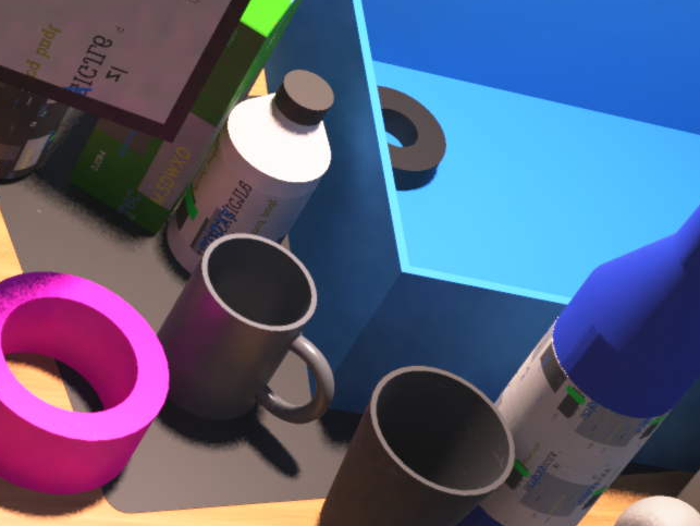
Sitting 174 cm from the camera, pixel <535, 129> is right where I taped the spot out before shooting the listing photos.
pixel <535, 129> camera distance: 174 cm
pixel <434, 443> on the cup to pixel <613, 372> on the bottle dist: 13 cm
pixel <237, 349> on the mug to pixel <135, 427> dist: 8 cm
